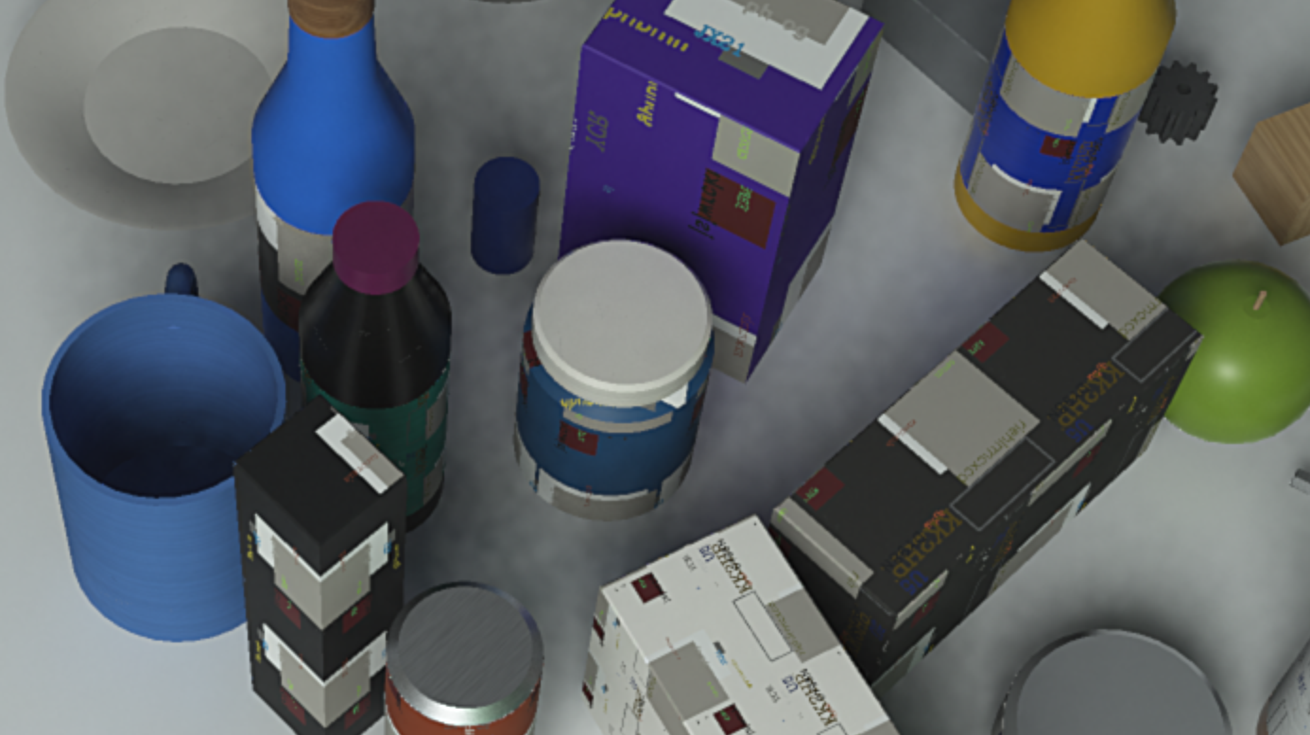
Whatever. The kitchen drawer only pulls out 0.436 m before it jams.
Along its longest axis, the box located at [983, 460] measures 0.177 m.
